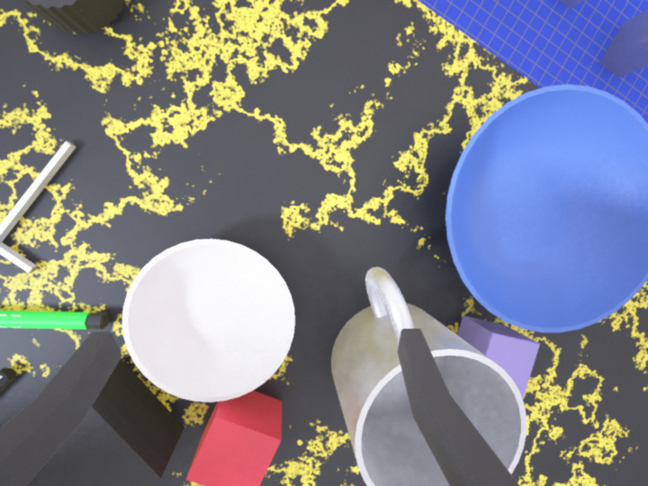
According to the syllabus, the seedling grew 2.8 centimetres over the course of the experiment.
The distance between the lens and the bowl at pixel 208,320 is 22.8 centimetres.
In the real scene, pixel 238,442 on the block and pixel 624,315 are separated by 30.3 centimetres, point to point.
